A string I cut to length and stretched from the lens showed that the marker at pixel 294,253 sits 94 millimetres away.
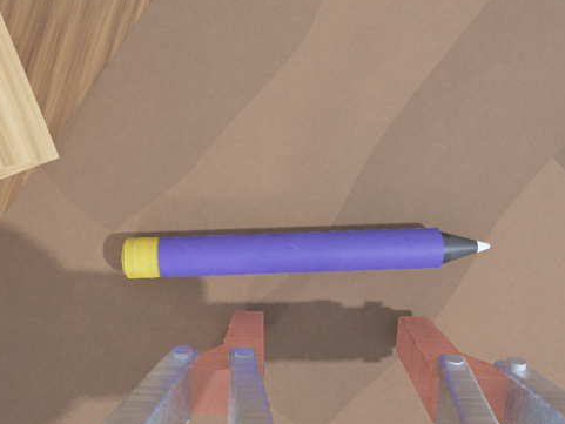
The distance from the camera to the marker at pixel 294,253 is 94 millimetres.
